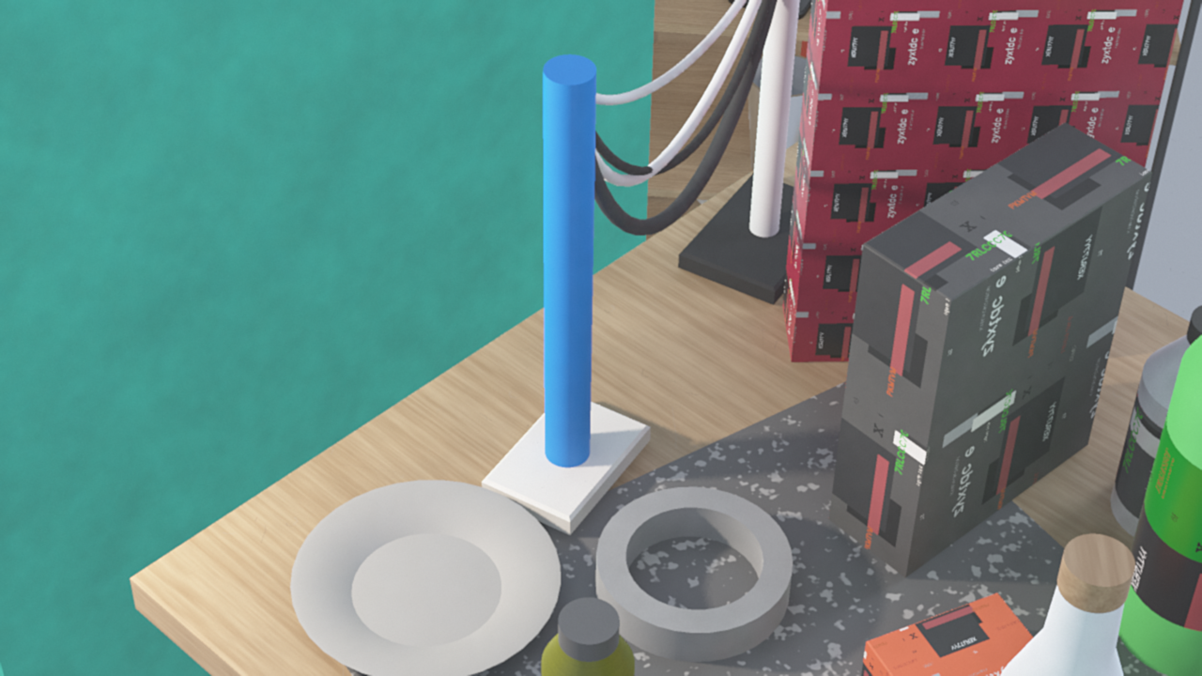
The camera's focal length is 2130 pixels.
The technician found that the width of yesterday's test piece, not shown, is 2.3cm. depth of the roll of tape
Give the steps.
Actual size ≈ 10.7 cm
Edges: (596, 574), (791, 574)
Apparent size = 791 - 596 = 195 px
Depth = focal length · actual size / apparent size = 2130 · 10.7 / 195 = 116.9 cm
